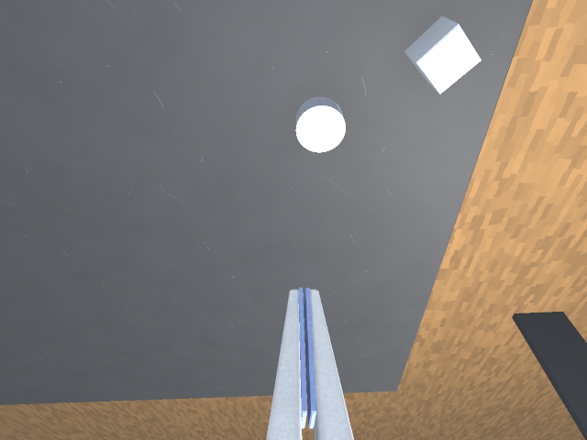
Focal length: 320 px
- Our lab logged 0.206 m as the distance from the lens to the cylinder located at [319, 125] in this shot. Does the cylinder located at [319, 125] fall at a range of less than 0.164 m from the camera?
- No.
